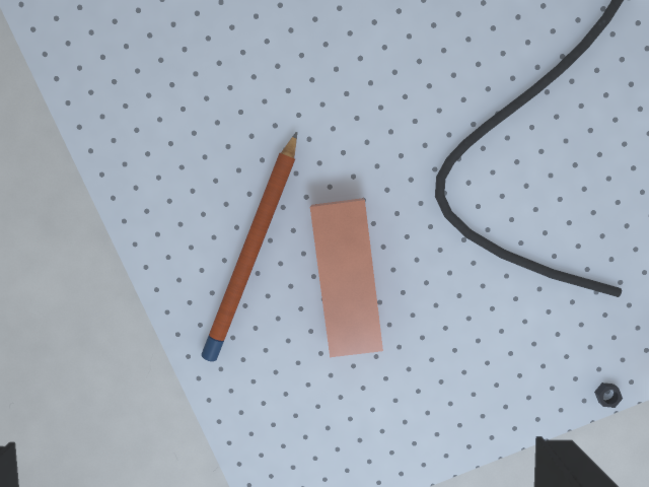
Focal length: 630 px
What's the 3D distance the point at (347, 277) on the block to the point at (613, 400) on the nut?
18.1cm.
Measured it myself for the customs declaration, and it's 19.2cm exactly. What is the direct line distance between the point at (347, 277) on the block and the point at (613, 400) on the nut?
19.2cm.
